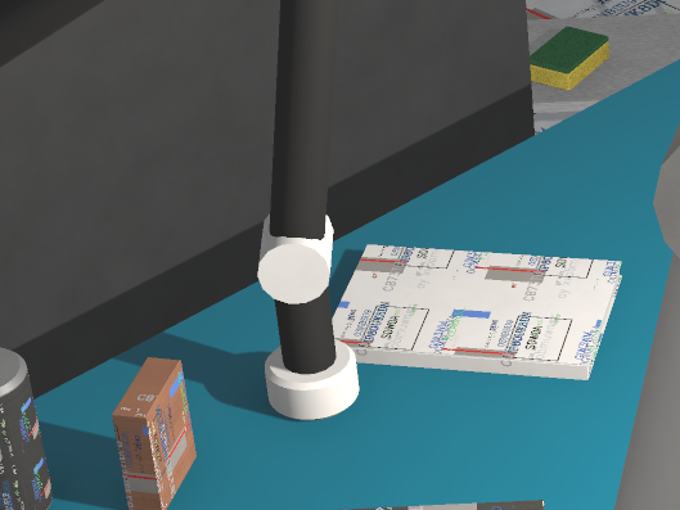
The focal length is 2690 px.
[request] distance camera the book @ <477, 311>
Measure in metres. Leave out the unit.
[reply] 2.09
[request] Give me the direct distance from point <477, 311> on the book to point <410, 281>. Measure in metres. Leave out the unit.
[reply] 0.07
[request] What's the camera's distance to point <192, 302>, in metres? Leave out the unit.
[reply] 2.48
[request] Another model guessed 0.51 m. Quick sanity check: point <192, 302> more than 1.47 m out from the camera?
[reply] yes
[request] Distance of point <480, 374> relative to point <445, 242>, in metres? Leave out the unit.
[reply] 0.19
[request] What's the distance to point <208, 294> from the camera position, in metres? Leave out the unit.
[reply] 2.49
